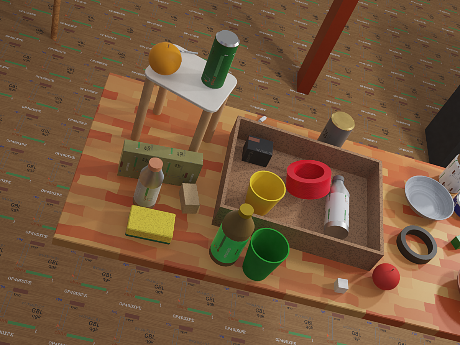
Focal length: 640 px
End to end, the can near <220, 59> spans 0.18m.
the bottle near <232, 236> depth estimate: 1.75m
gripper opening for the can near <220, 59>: 0.07m
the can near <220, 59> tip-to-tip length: 0.18m
